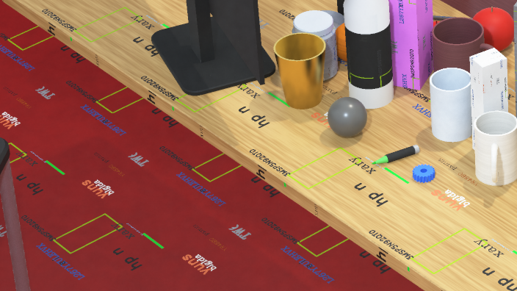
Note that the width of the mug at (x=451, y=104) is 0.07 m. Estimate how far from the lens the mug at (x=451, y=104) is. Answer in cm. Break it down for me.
Actual size: about 7.0 cm (given)
Edge pixels: (430, 105), (470, 104)
Size in pixels = sqrt((470 - 430)^2 + (105 - 104)^2) = 40 px
Focal length: about 2490 px
Distance = focal length * actual size / size in pixels = 2490 * 7.0 / 40 = 435.8 cm
